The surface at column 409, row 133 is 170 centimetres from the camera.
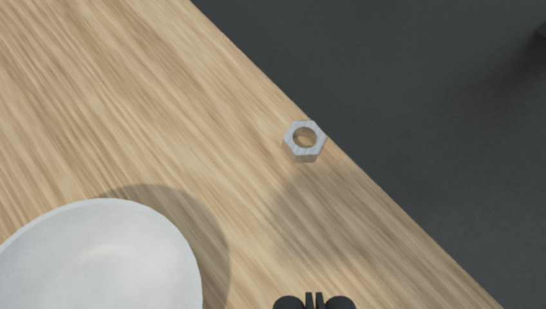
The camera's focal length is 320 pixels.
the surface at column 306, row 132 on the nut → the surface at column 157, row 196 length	13.6 centimetres
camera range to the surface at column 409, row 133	170 centimetres
